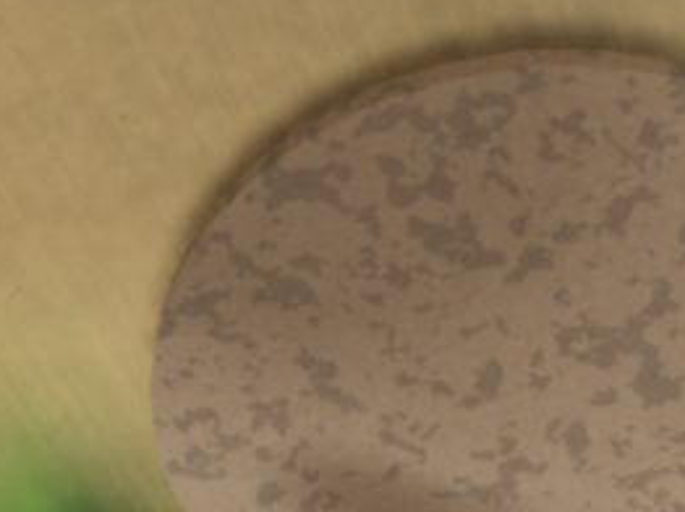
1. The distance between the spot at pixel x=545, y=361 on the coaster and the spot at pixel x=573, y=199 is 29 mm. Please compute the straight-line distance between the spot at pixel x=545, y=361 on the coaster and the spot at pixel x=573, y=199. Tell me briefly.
I get 29 mm.
